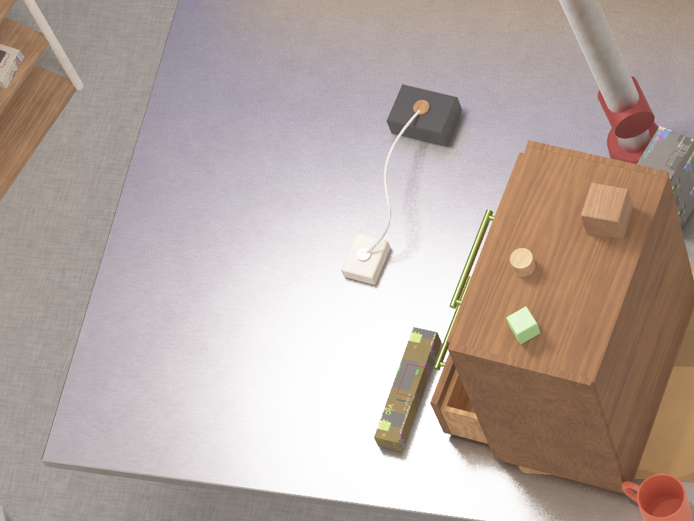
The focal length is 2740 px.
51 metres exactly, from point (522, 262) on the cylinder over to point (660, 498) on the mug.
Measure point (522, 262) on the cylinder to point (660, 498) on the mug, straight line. I think there's been a mix-up: it looks like 0.5 metres, not 51 metres.
